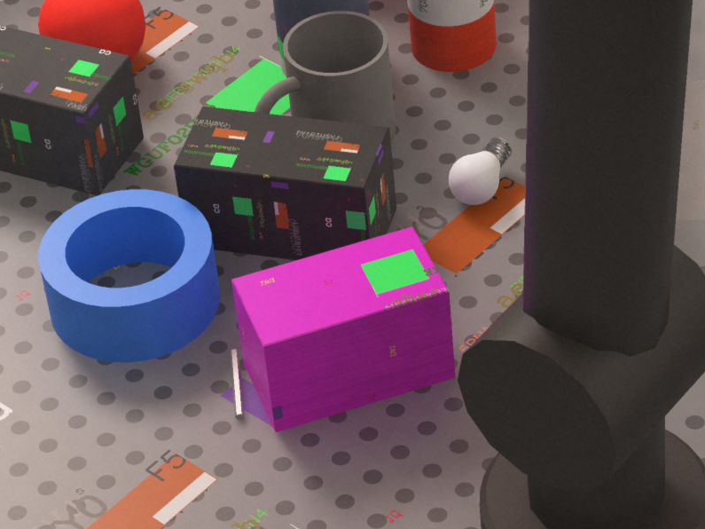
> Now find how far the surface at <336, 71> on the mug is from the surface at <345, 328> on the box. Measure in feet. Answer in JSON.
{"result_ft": 1}
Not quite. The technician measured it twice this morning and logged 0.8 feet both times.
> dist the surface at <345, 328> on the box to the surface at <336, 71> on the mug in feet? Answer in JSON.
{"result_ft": 0.8}
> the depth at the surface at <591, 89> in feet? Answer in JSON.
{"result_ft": 3.4}
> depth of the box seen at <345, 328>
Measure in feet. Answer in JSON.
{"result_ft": 4.2}
